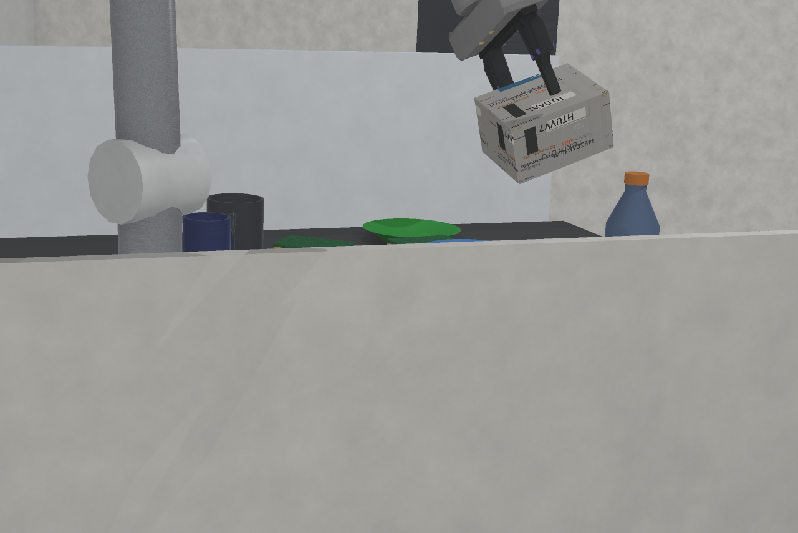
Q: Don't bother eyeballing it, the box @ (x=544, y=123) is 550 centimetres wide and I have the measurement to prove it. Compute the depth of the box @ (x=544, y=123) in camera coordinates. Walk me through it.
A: 550 centimetres can't be right, so I'll go by the picture.
Actual size ≈ 12.4 cm
Edge pixels: (482, 146), (609, 99)
Size in the image = √((609 - 482)² + (146 - 99)²) = 135 px
Focal length ≈ 1320 px
Depth = focal length · actual size / size in the image = 1320 · 12.4 / 135 = 121.2 cm
